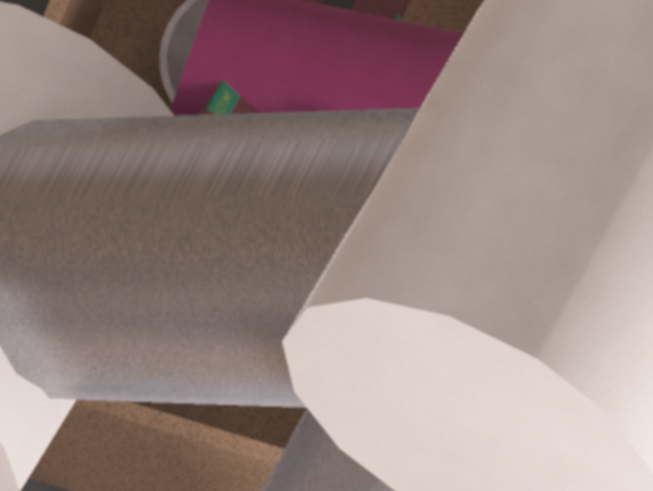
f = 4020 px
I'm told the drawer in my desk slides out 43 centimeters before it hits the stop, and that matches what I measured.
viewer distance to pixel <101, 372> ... 109.1 centimeters
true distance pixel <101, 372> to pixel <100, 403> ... 41.2 centimeters
